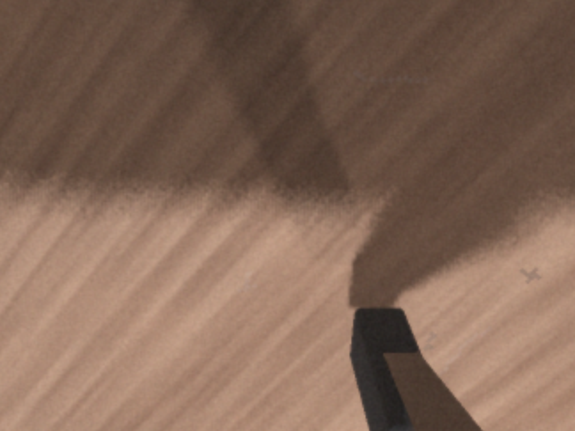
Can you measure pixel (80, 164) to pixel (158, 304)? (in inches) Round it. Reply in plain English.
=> Roughly 1 in in a straight line.
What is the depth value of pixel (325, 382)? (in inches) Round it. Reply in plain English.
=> It's 5 in away.
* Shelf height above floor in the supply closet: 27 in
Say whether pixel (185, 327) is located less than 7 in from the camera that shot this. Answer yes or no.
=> yes
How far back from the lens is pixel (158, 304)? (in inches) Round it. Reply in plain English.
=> 4 in or so.
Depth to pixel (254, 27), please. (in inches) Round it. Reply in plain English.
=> Around 4 in.
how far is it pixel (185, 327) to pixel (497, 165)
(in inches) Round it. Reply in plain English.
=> Approximately 2 in.
